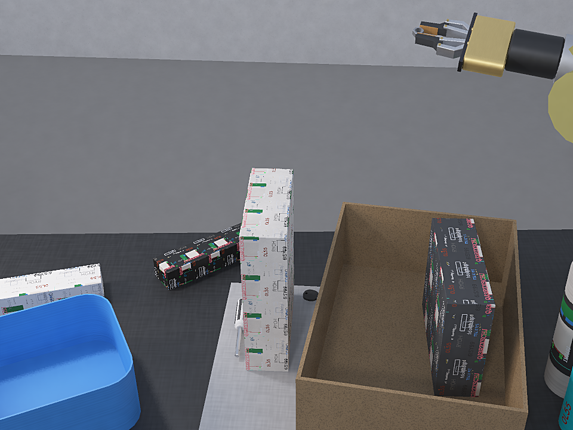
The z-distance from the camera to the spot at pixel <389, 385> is 42 in.
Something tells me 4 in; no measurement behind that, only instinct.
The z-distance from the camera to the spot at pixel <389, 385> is 42 in.
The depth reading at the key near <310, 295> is 48 in.
